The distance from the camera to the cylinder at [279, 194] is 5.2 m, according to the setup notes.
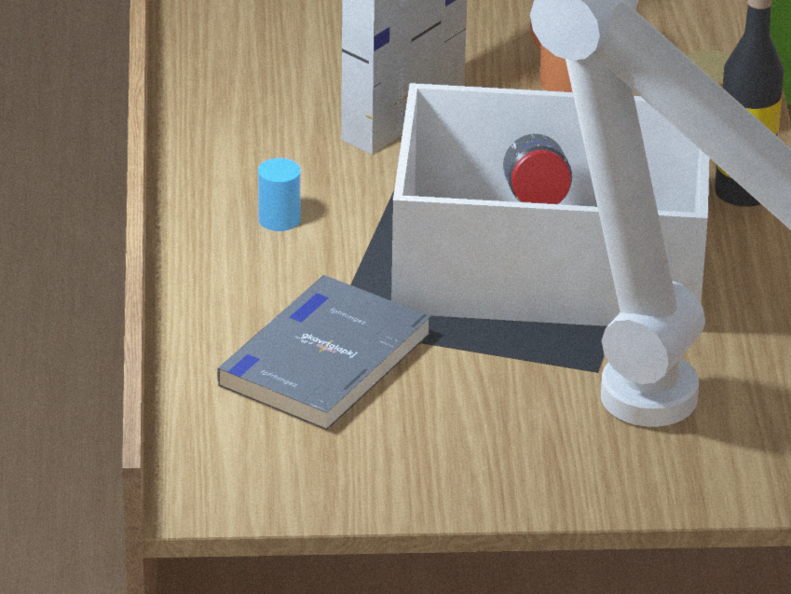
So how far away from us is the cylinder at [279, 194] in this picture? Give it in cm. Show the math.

Depth ~ 520.0 cm (as stated)
No estimate is needed, so the answer is 520.0 cm.
